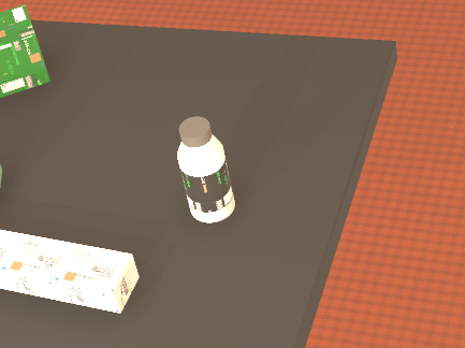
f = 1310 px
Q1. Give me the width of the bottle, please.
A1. ~0.04 m

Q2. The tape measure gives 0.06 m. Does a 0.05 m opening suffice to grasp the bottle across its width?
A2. No

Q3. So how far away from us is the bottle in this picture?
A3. ~1.73 m

